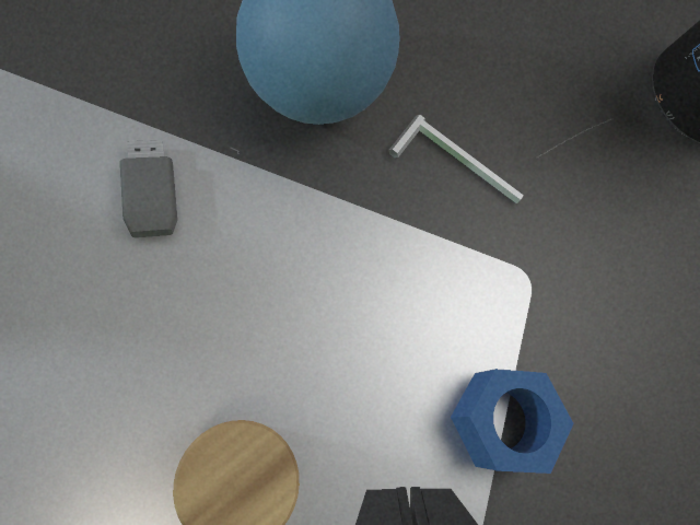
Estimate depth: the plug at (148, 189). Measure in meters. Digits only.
0.223

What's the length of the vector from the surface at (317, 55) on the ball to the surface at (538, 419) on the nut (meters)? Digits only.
0.169

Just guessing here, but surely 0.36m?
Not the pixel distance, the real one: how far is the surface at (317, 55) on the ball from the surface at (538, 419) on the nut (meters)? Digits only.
0.169

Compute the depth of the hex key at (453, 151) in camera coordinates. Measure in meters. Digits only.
0.267

